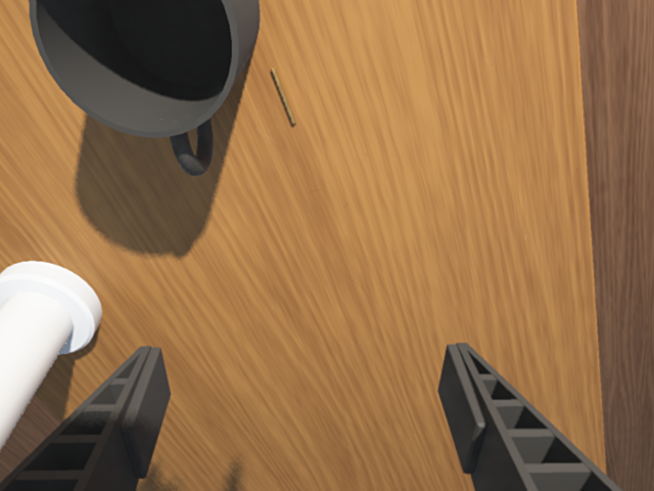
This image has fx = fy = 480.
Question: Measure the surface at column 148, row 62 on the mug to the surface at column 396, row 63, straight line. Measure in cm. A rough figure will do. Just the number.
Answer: 16

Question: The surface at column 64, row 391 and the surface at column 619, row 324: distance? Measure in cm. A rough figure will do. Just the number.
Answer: 139

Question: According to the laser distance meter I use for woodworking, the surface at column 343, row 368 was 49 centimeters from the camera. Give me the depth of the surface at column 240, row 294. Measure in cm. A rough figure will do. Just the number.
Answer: 44

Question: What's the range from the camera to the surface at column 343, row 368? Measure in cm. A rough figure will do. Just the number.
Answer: 49

